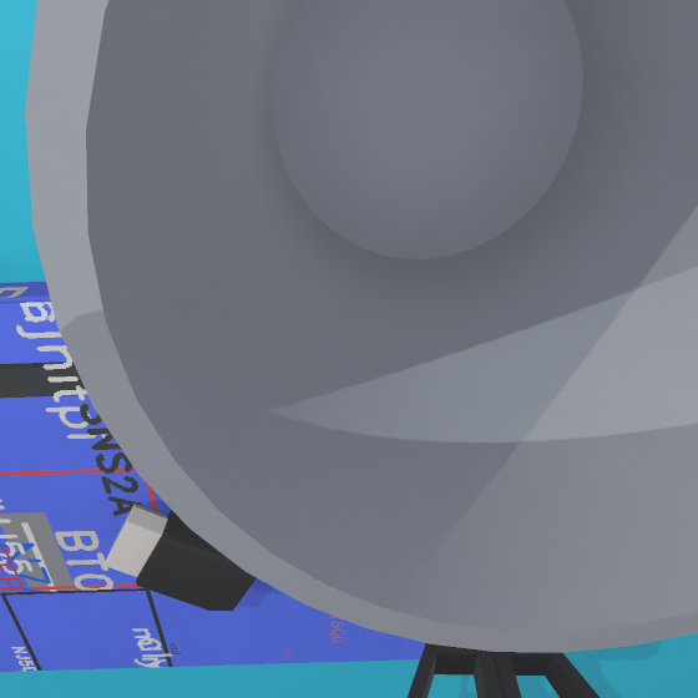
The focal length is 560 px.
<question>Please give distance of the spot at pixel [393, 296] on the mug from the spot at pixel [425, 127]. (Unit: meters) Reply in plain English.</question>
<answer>Straight line: 0.037 meters.</answer>
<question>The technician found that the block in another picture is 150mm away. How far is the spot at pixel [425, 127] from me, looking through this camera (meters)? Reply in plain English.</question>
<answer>The depth is 0.118 meters.</answer>
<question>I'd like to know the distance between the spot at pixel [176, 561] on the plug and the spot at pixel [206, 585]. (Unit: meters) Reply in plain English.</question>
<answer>They're about 0.012 meters apart.</answer>
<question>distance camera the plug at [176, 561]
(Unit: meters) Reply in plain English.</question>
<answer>0.151 meters or so.</answer>
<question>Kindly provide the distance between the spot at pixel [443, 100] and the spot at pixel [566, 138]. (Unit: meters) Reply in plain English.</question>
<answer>It comes to 0.028 meters.</answer>
